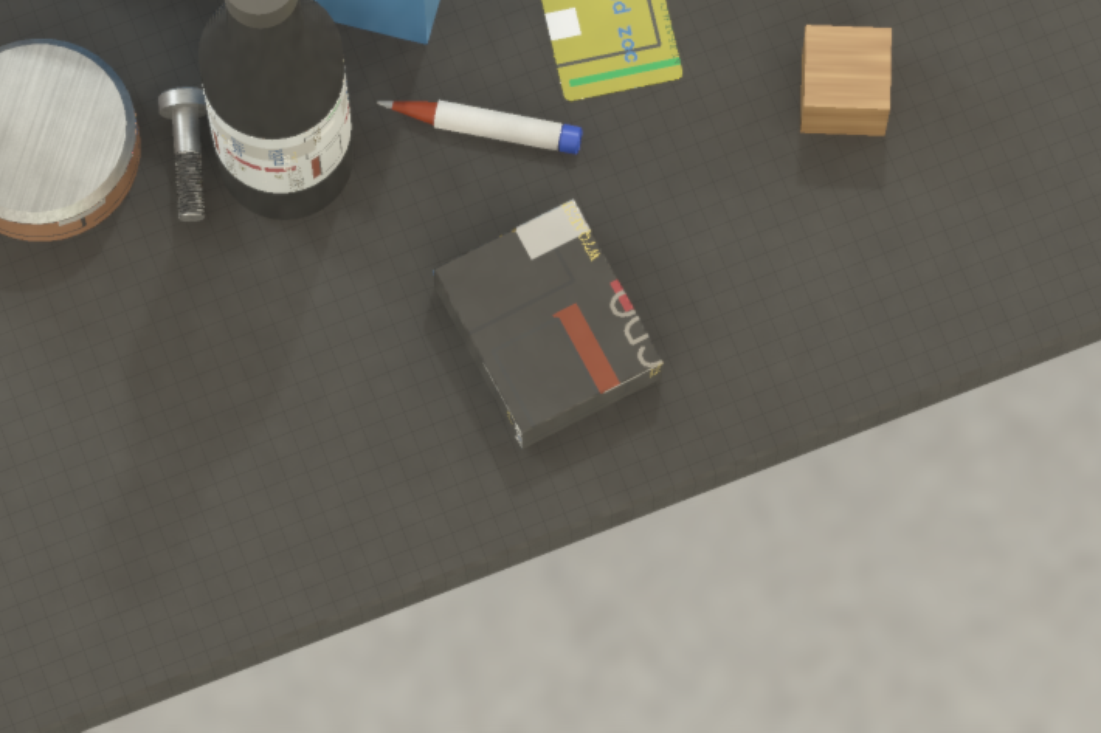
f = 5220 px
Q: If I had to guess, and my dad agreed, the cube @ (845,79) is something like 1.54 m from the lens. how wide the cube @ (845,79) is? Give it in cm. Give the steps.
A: Depth: about 229.3 cm
Opposite edges: (803, 79), (889, 81)
Span in the image = sqrt((889 - 803)^2 + (81 - 79)^2) = 86 px
True span = depth * span in the image / focal length = 229.3 * 86 / 5220 = 3.8 cm
